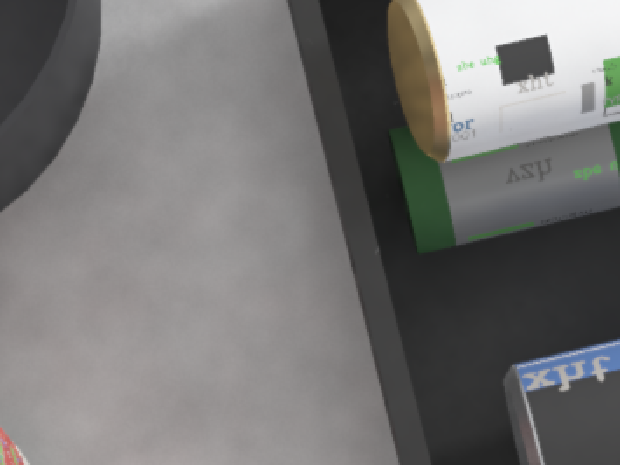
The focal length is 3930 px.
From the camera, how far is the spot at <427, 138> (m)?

1.45 meters.

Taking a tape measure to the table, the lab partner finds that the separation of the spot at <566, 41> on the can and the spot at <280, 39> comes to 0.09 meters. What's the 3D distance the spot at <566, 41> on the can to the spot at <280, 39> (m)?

0.09 meters.

